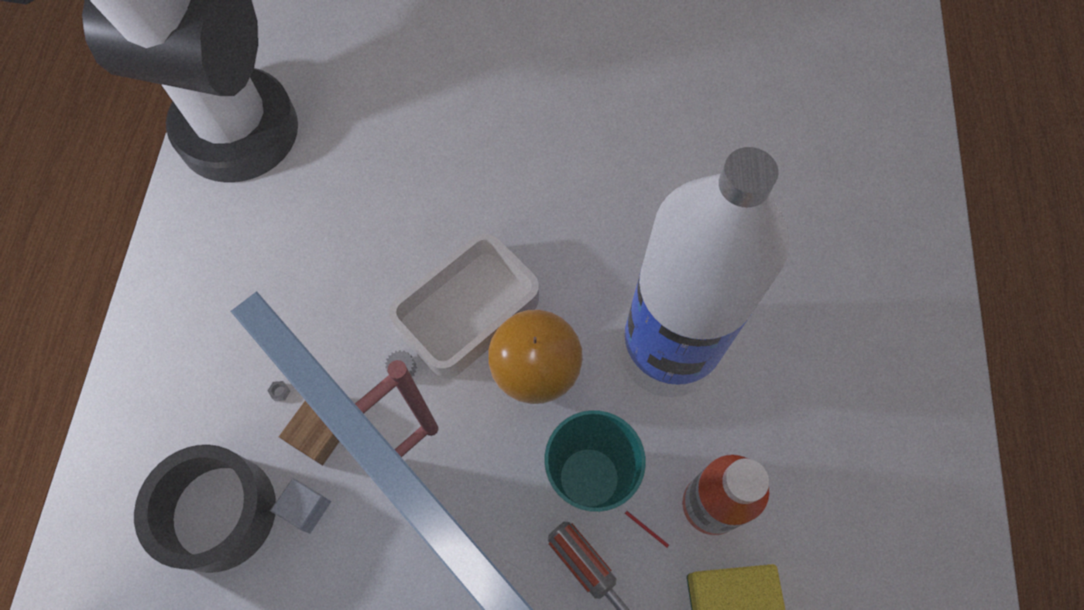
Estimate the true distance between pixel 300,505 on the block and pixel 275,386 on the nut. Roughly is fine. 12 centimetres
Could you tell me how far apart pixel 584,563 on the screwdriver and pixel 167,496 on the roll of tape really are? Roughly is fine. 35 centimetres
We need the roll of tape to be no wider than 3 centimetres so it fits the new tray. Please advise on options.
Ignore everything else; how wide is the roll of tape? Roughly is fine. 11 centimetres
